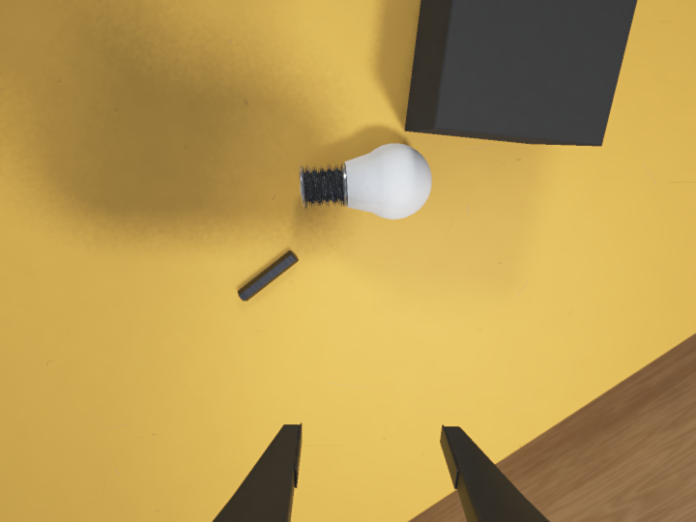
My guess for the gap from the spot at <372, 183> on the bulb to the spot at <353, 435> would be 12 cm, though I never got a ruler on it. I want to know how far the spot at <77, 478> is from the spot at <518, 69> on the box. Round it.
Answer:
about 39 cm
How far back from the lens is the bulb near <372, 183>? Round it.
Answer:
about 24 cm
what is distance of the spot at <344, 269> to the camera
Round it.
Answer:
about 29 cm
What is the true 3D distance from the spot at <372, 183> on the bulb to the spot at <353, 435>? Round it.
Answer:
about 19 cm
